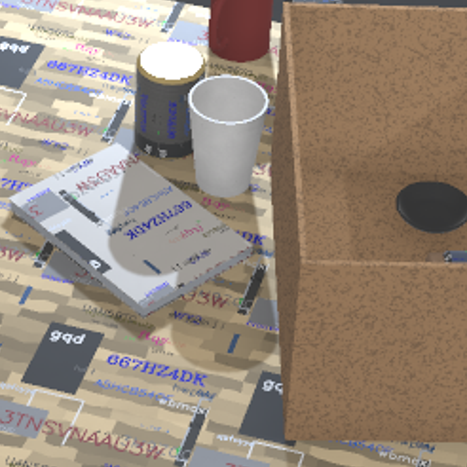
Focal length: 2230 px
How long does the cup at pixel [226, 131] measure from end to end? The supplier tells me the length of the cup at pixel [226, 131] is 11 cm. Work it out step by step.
Physical size = 11.0 cm (as stated)
So the length is 11.0 cm.
